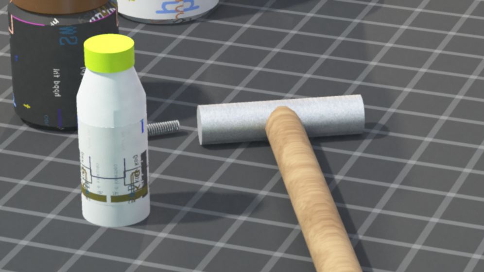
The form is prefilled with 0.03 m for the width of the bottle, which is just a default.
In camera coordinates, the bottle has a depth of 1.28 m.
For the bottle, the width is 0.04 m.
